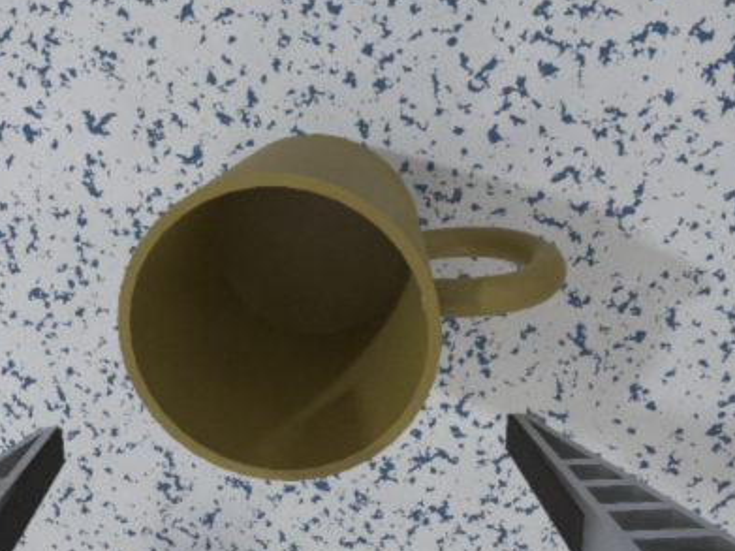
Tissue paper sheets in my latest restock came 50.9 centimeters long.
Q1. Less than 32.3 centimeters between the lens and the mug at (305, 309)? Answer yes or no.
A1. yes

